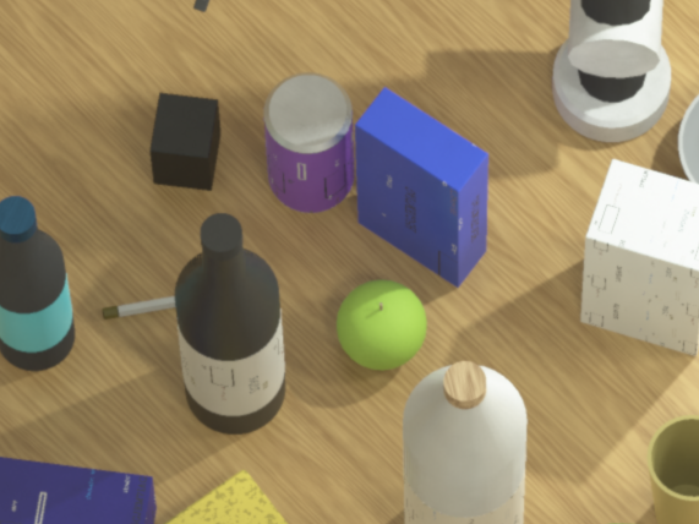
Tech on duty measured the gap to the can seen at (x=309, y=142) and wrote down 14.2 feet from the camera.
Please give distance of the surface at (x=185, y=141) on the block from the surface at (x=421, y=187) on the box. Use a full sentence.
The vector from the surface at (x=185, y=141) on the block to the surface at (x=421, y=187) on the box has a length of 0.7 feet.

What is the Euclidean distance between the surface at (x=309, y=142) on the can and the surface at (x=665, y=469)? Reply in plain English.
Straight-line distance, the surface at (x=309, y=142) on the can to the surface at (x=665, y=469): 1.2 feet.

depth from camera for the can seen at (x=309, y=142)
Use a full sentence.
The camera sees the can seen at (x=309, y=142) at a depth of 14.2 feet.

